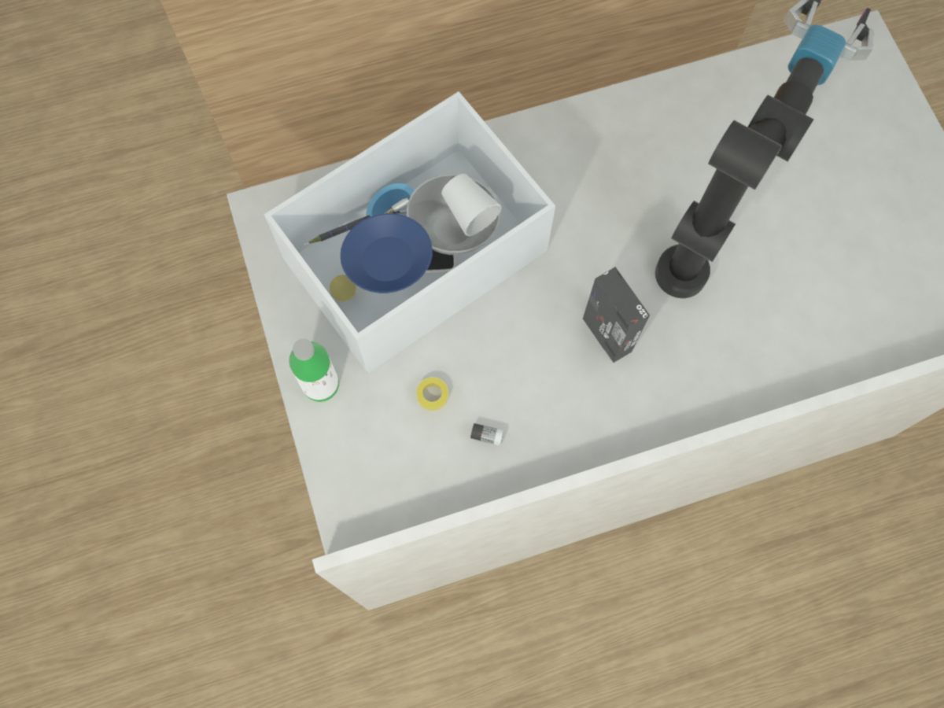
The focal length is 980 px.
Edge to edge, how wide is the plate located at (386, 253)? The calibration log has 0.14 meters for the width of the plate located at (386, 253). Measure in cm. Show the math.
Physical size ≈ 14.0 cm (as stated)
No estimate is needed, so the answer is 14.0 cm.
